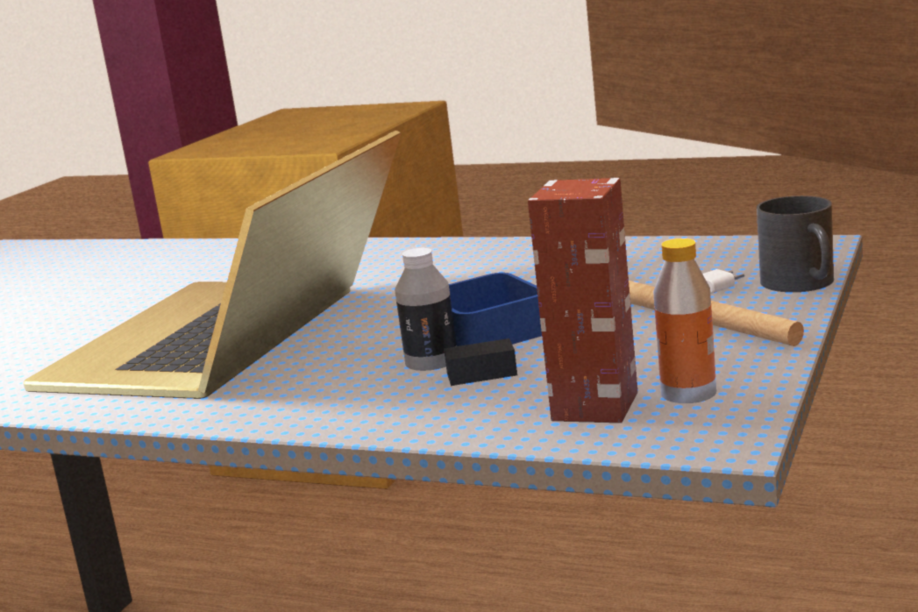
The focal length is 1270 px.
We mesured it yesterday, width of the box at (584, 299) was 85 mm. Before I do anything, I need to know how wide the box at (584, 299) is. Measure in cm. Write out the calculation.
True size ≈ 8.5 cm (from the question)
So the width is 8.5 cm.
